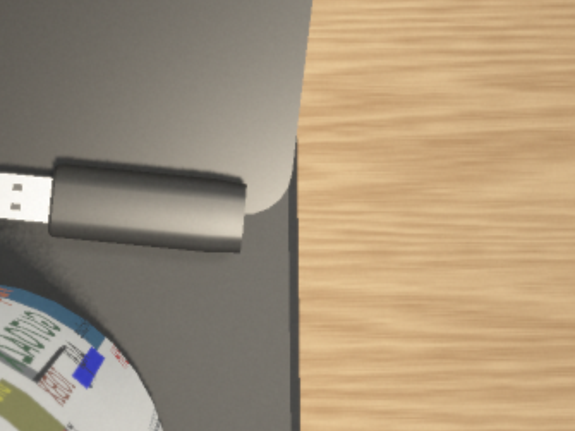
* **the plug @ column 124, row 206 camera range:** 21.1 centimeters
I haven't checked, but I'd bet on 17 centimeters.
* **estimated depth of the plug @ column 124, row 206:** 21.1 centimeters
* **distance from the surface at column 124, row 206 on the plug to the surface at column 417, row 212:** 89.2 centimeters
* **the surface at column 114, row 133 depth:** 22.2 centimeters
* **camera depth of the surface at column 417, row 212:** 109.1 centimeters
